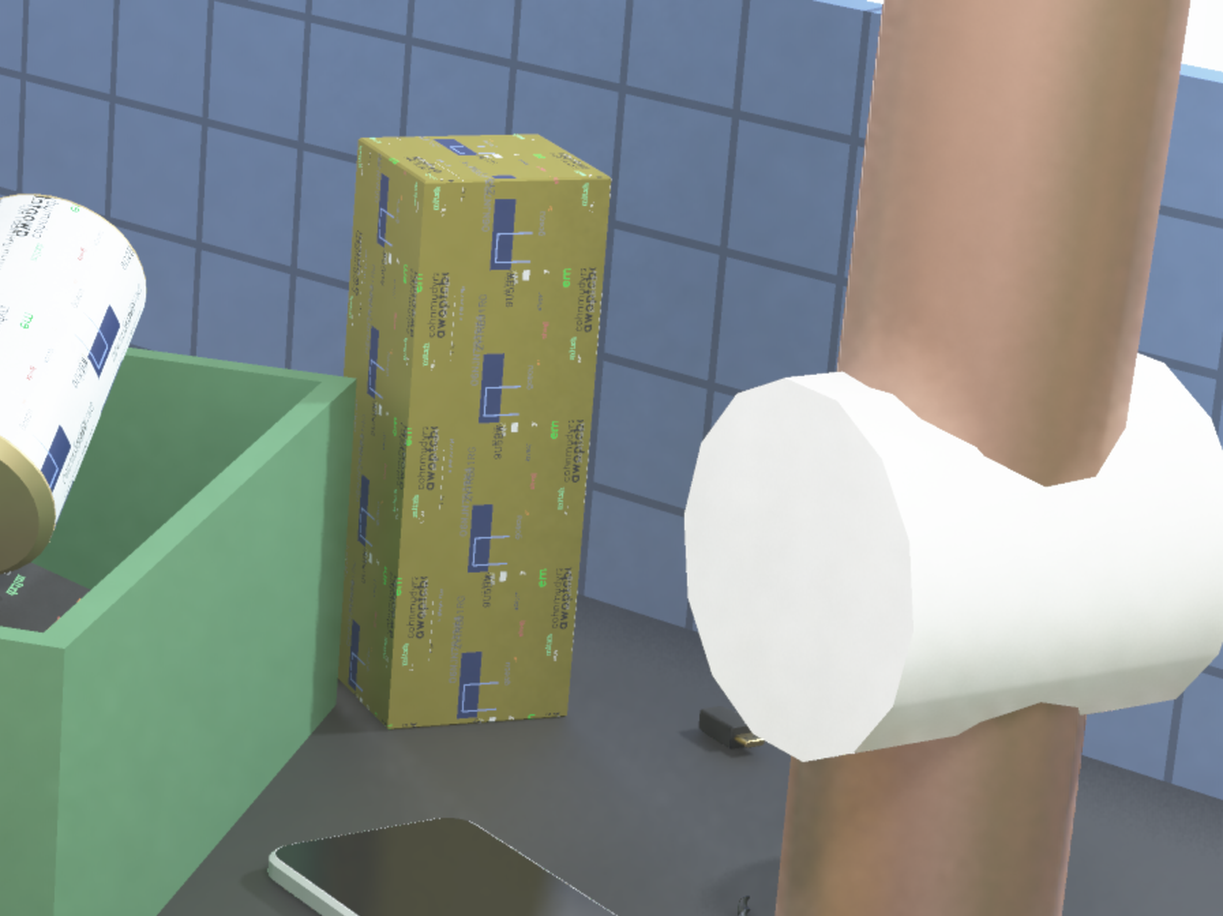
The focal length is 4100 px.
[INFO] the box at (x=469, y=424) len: 0.21 m.
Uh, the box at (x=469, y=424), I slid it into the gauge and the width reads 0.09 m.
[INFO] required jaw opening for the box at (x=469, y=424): 0.09 m.
